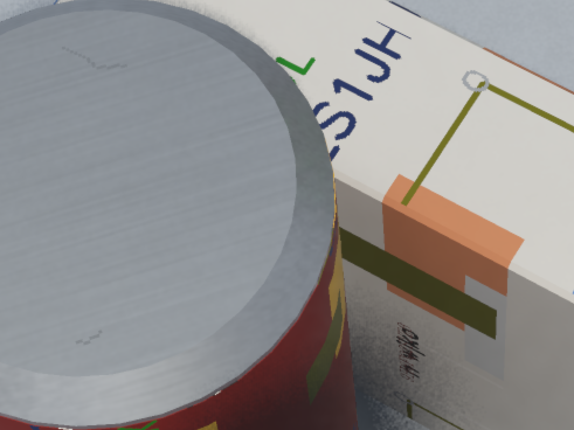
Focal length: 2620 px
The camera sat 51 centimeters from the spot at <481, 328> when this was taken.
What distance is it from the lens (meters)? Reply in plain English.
The z-distance from the camera to the spot at <481, 328> is 0.51 m.
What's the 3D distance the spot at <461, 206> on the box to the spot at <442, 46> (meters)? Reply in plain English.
Taking depth into account, the spot at <461, 206> on the box and the spot at <442, 46> are 0.034 m apart.
